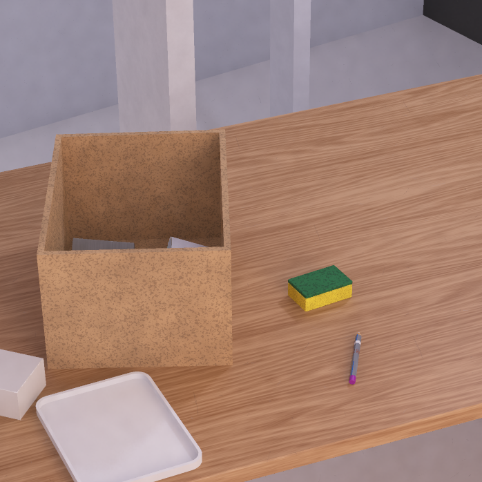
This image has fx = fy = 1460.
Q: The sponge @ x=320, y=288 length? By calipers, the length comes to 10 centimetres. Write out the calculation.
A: True size = 10.0 cm (from the question)
No estimate is needed, so the answer is 10.0 cm.
